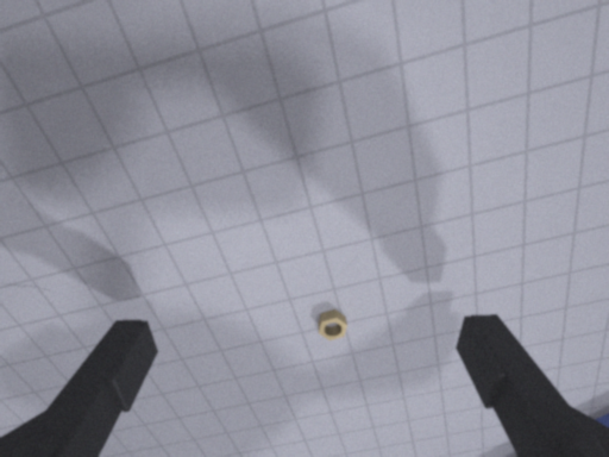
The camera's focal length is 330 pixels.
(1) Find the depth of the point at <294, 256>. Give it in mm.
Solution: 113 mm
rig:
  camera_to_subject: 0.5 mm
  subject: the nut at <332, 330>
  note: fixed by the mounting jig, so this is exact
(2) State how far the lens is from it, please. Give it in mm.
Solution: I think there's been a mix-up: it looks like 125 mm, not 0.5 mm.
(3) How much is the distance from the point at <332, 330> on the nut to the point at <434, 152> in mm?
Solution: 72 mm
